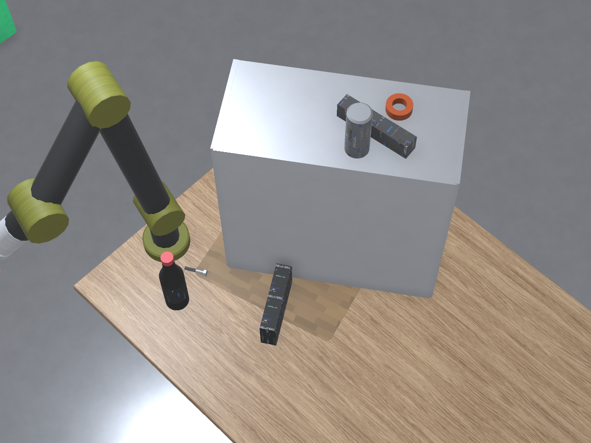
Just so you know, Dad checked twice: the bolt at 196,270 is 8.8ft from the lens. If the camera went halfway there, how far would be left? 4.4ft
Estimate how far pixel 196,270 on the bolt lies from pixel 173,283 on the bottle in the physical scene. 0.6ft
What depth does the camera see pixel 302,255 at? 8.4ft
